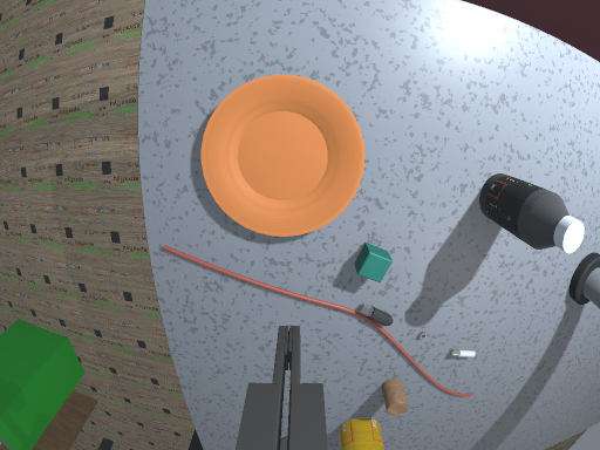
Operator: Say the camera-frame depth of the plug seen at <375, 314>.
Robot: 34.1 cm.
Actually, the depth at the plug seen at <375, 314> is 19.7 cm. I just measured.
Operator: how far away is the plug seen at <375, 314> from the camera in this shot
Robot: 19.7 cm.
